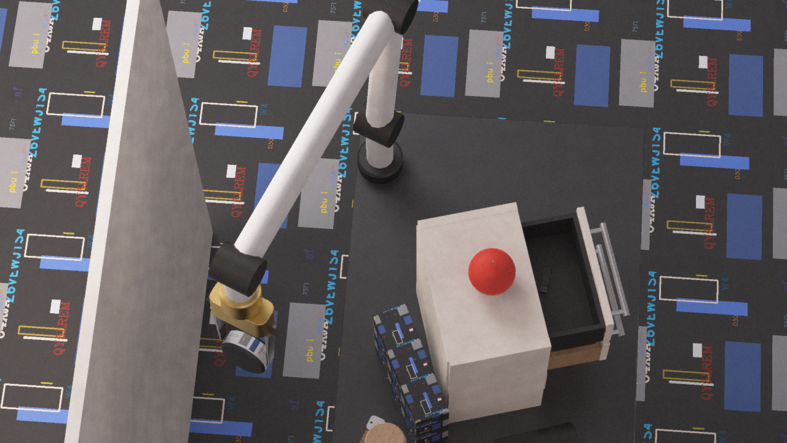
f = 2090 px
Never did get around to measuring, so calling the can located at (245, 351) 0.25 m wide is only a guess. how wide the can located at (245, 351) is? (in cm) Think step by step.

Distance ≈ 347.2 cm
Edges: (224, 340), (266, 361)
Apparent span = sqrt((266 - 224)^2 + (361 - 340)^2) = 47 px
Real span = distance * apparent span / focal length = 347.2 * 47 / 2090 = 7.8 cm
